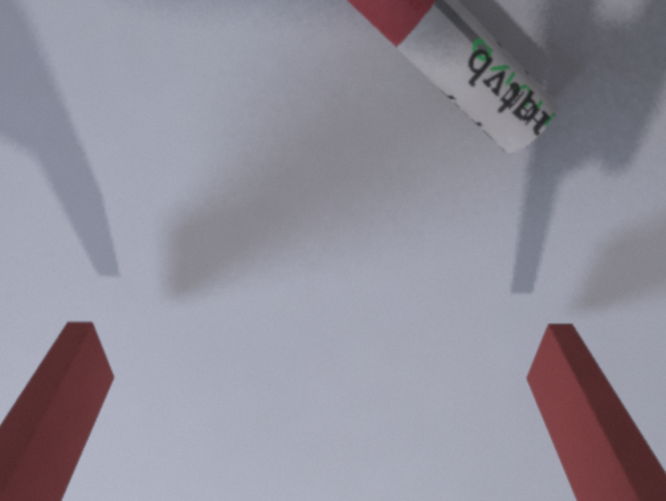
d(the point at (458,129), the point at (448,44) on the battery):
2.4 centimeters
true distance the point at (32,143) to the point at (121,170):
2.2 centimeters
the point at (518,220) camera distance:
13 centimeters
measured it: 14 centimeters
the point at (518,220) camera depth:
14 centimeters
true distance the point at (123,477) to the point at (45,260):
8.9 centimeters
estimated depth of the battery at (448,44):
10.9 centimeters
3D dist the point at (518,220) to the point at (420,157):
3.4 centimeters
